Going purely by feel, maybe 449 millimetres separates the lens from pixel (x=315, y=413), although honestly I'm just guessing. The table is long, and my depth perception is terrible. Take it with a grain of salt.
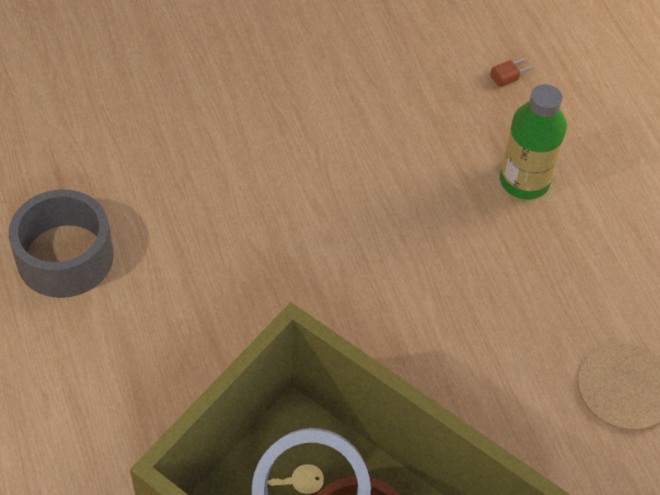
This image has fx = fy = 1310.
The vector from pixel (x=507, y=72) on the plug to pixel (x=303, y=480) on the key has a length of 523 millimetres.
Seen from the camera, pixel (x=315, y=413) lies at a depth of 1186 millimetres.
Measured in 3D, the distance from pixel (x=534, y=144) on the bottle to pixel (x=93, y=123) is 460 millimetres.
